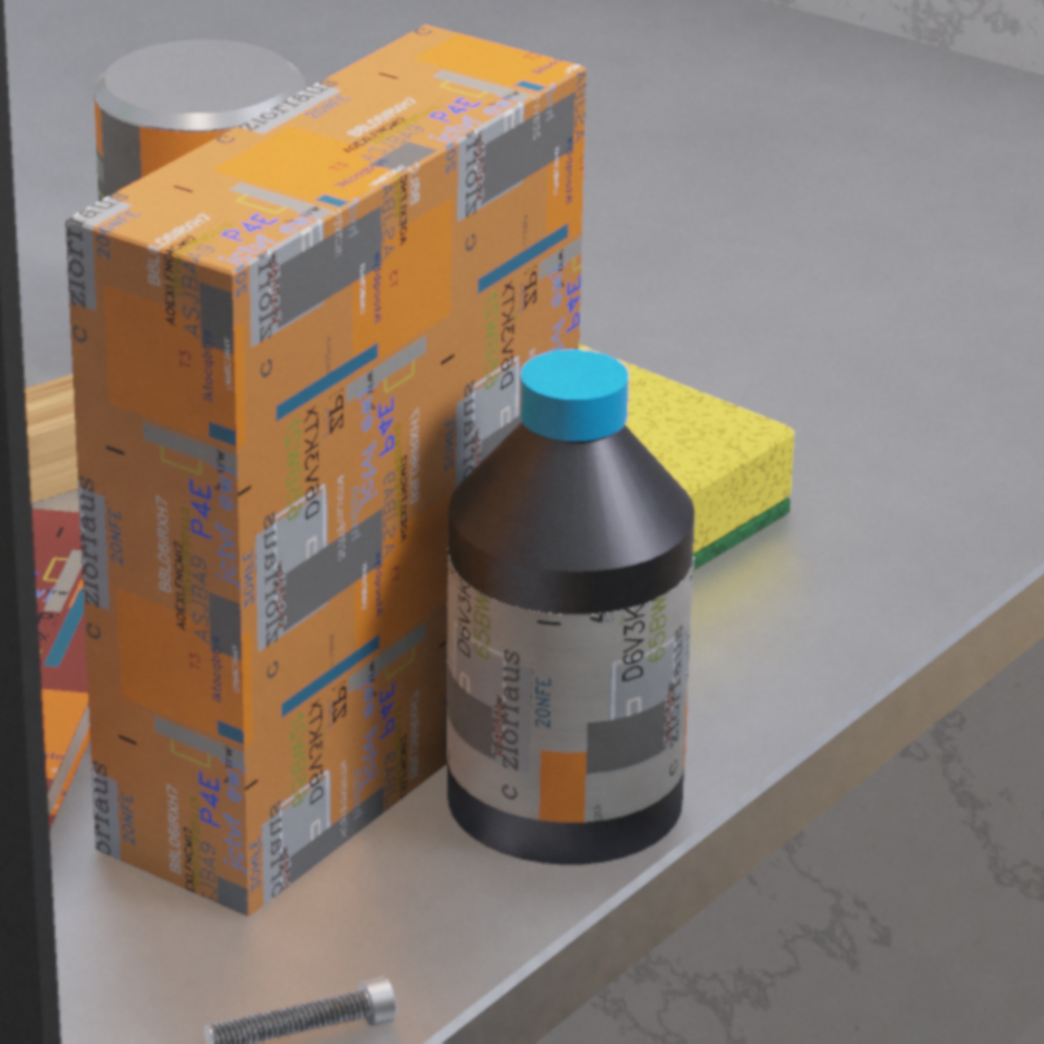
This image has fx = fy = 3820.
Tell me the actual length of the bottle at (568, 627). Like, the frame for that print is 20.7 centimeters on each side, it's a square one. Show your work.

Distance from the camera ≈ 108.3 cm
Edge pixels: (566, 864), (574, 350)
Size in the image = √((574 - 566)² + (864 - 350)²) = 514 px
True size = distance from the camera · size in the image / focal length = 108.3 · 514 / 3820 = 14.6 cm
